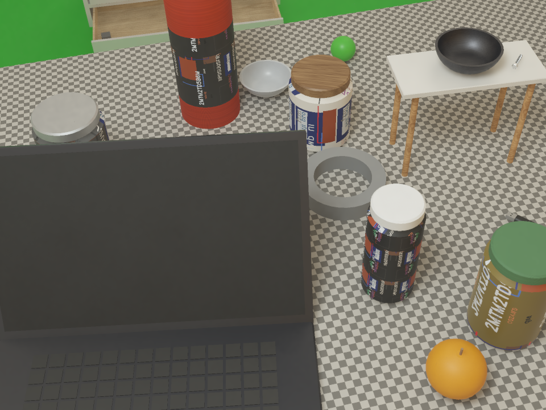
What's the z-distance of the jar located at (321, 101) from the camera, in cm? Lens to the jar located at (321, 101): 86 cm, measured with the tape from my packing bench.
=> 86 cm
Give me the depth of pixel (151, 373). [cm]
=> about 70.2 cm
